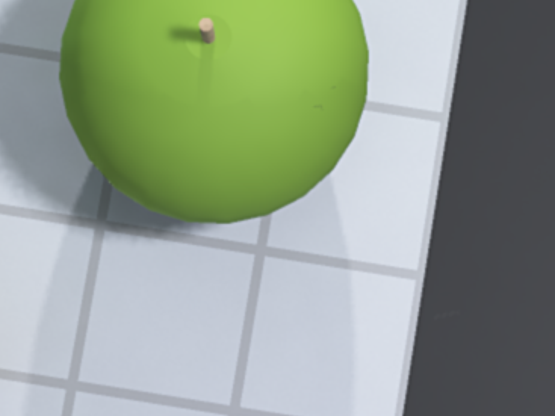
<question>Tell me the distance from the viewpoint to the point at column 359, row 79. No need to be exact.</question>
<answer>around 19 inches</answer>
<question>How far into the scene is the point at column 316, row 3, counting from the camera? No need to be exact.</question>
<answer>around 19 inches</answer>
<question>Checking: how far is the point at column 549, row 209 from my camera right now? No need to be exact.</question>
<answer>around 21 inches</answer>
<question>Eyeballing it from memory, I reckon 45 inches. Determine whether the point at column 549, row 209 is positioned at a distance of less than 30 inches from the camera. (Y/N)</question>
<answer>Y</answer>
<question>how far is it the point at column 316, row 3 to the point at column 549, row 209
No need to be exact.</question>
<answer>around 3 inches</answer>
